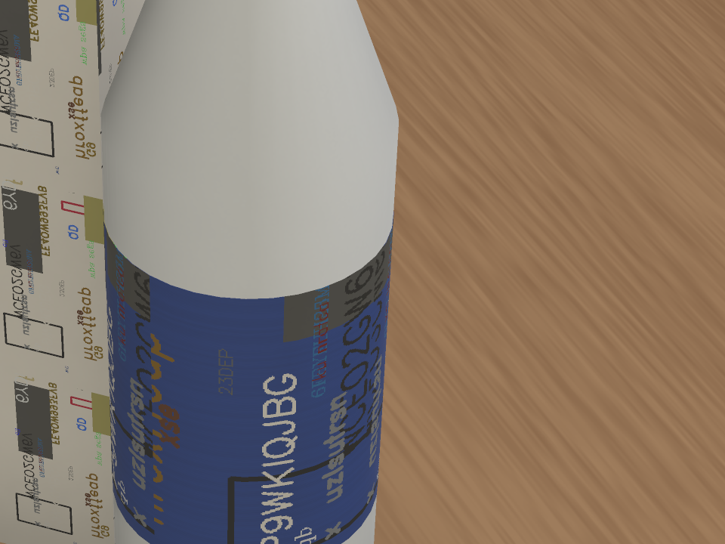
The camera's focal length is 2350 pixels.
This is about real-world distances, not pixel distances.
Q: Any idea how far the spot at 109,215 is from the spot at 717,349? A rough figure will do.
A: About 9 inches.
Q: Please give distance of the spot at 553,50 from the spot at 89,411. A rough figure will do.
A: About 11 inches.
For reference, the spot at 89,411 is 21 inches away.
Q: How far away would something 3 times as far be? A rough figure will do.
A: 63 inches.
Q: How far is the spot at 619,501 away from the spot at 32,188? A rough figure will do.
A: About 7 inches.
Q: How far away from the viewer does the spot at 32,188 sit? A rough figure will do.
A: About 20 inches.
